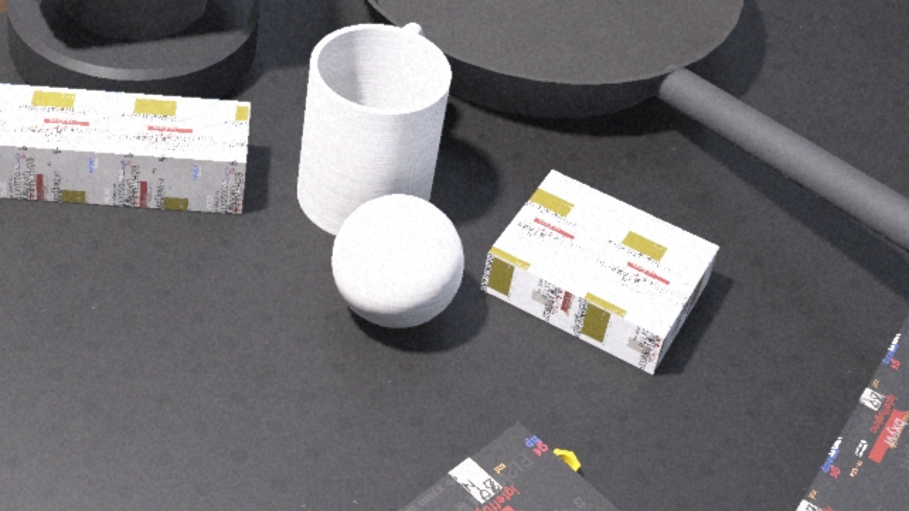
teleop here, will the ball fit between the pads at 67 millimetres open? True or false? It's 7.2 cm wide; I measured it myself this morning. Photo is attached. false
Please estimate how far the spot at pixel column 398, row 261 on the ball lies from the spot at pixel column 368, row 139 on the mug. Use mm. 80 millimetres
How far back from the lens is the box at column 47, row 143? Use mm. 929 millimetres
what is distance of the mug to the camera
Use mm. 906 millimetres
